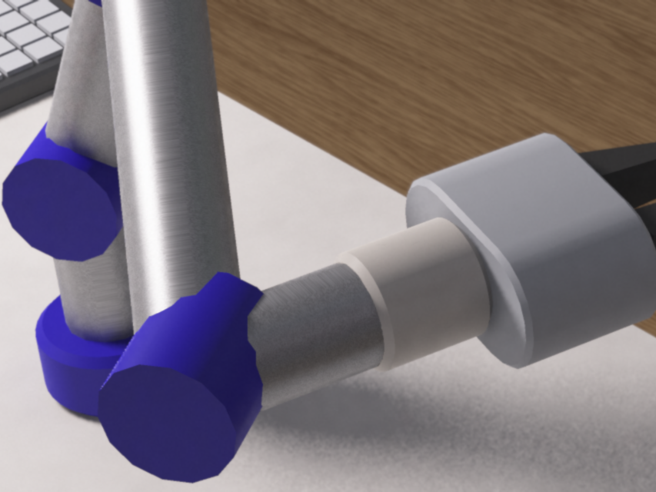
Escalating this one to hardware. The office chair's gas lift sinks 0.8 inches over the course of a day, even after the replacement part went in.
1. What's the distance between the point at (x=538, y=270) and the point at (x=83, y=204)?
About 10.5 inches, straight-line.
